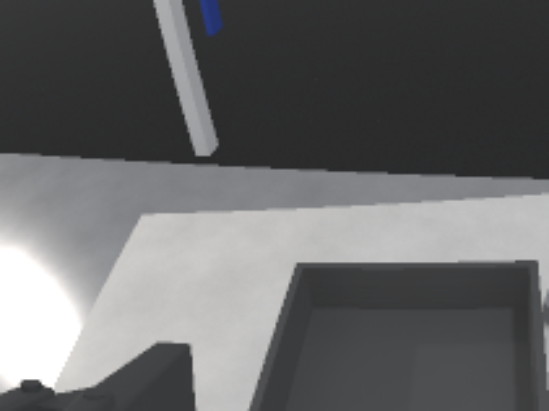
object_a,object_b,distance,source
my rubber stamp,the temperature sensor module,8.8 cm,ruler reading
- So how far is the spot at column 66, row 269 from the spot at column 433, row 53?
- approx 198.7 cm
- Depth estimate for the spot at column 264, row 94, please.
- Looks like 226.4 cm.
